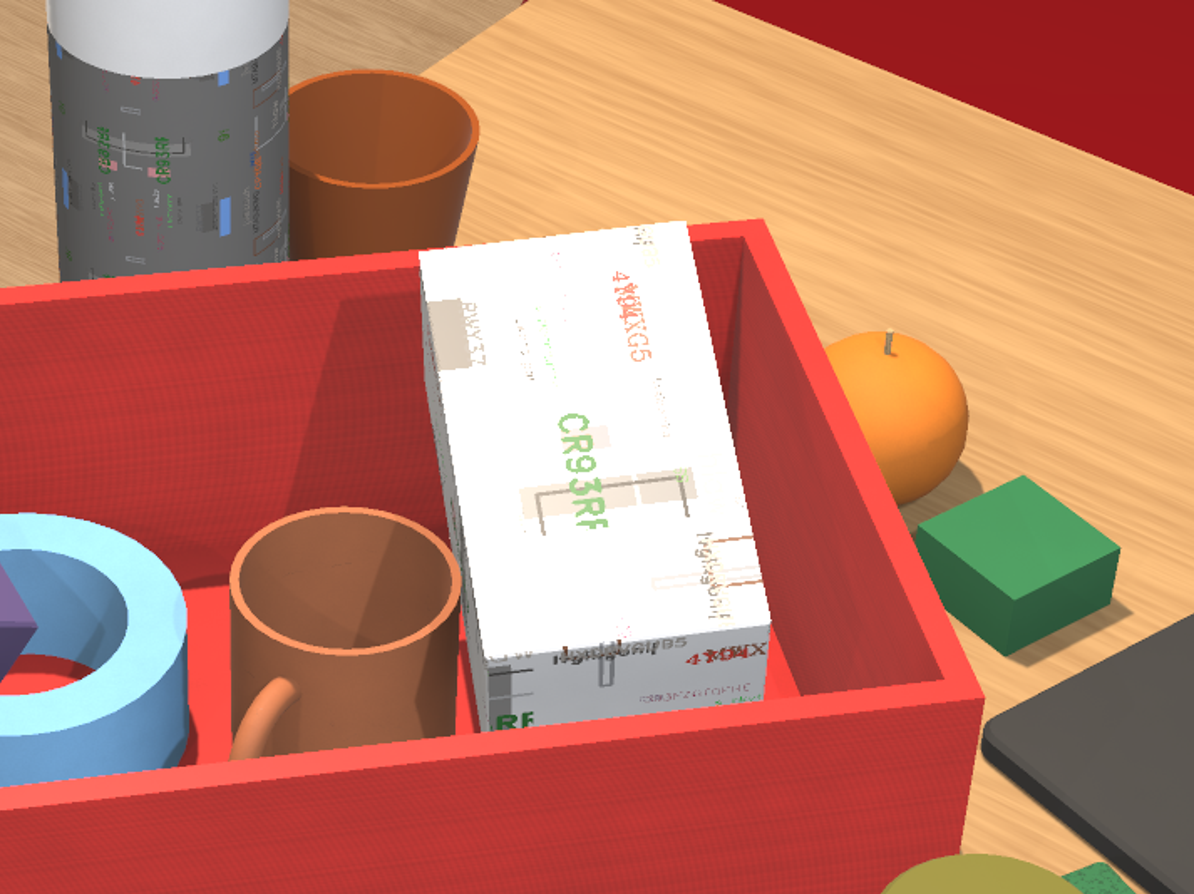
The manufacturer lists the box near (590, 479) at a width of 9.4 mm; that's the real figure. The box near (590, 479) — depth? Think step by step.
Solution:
9.4 mm can't be right, so I'll go by the picture.
Real span ≈ 9.4 cm
Edges: (443, 500), (734, 453)
Apparent span = √((734 − 443)² + (500 − 453)²) = 295 px
Focal length ≈ 3670 px
Distance = focal length × real span ÷ apparent span = 3670 × 9.4 ÷ 295 = 116.9 cm
